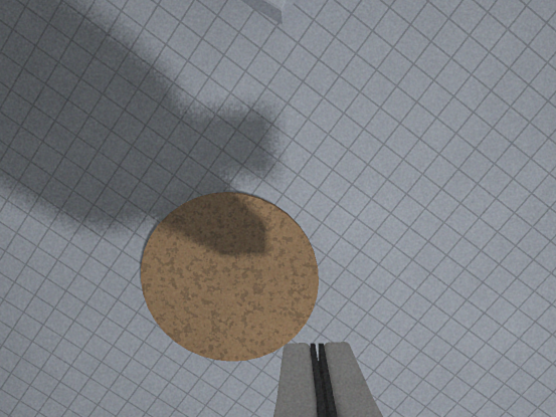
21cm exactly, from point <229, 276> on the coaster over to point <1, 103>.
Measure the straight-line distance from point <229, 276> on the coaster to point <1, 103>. 21cm
